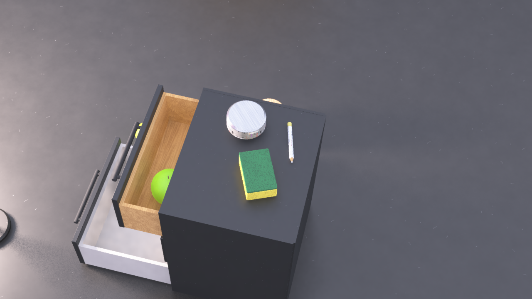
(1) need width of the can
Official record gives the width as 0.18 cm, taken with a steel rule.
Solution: About 8 cm, going by the photo. Is 0.18 cm a typo?
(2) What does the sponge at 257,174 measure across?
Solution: 7 cm
